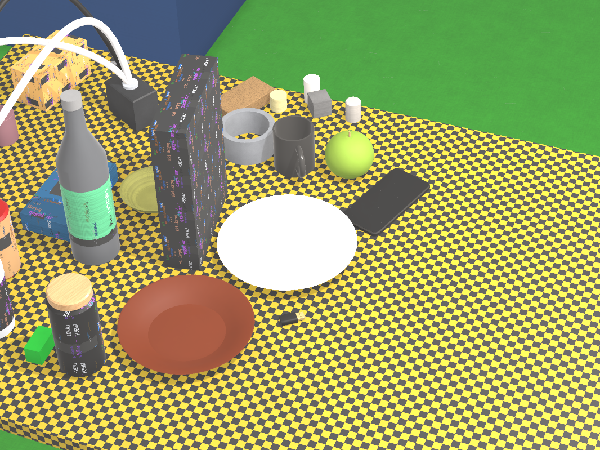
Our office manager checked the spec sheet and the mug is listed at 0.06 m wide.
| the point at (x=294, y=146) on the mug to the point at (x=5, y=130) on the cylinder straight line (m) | 0.46 |
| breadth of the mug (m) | 0.06 |
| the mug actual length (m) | 0.09 |
